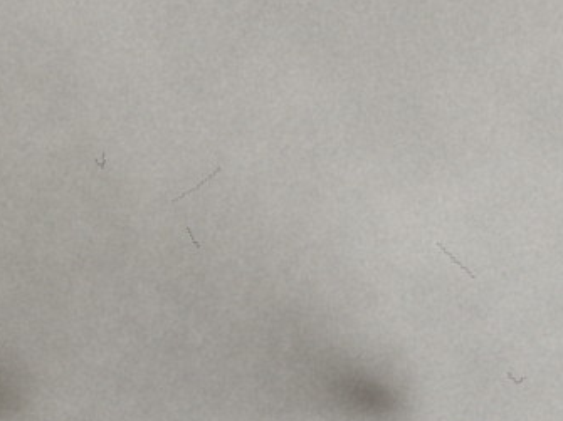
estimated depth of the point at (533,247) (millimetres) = 140
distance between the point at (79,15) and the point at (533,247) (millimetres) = 111
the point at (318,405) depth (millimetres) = 144
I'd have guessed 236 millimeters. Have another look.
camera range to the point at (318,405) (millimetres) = 144
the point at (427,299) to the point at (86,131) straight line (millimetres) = 85
